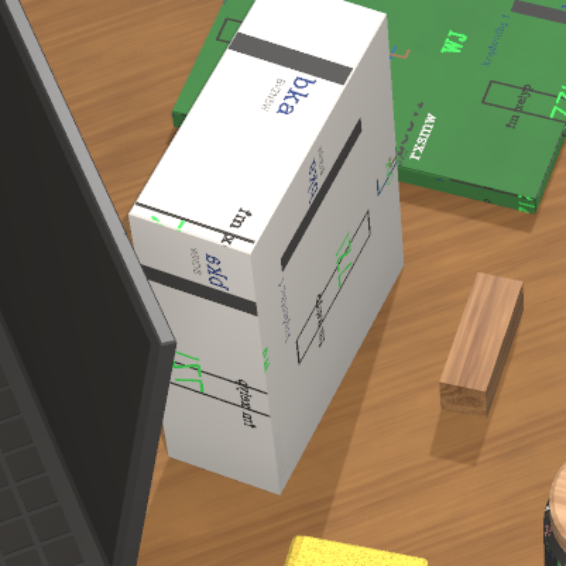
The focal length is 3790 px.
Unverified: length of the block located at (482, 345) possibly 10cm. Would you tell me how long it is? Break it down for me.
Distance ≈ 190.5 cm
Edge pixels: (459, 411), (504, 278)
Span in pixels = √((504 − 459)² + (411 − 278)²) = 140 px
Real span = distance × span in pixels ÷ focal length = 190.5 × 140 ÷ 3790 = 7.0 cm
